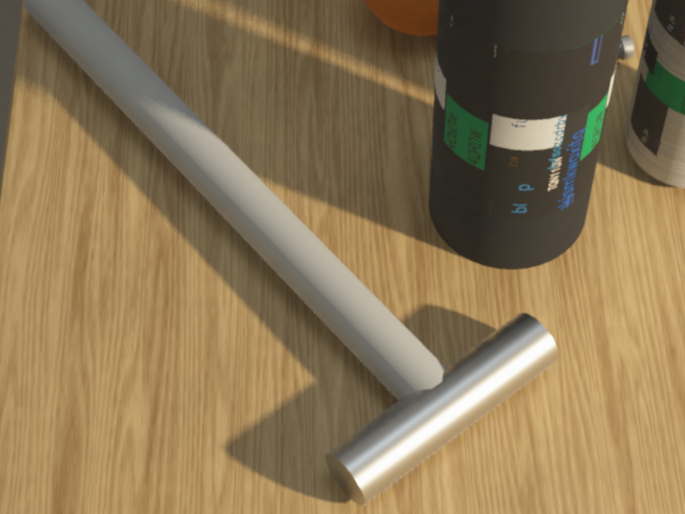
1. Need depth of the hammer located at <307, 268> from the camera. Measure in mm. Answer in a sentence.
In camera coordinates, the hammer located at <307, 268> has a depth of 699 mm.
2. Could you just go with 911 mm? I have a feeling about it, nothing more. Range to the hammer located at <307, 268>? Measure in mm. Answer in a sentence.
The hammer located at <307, 268> has a depth from the camera of 699 mm.
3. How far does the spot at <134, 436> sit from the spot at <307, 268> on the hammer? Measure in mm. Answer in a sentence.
As the crow flies, the spot at <307, 268> on the hammer to the spot at <134, 436> is 107 mm.
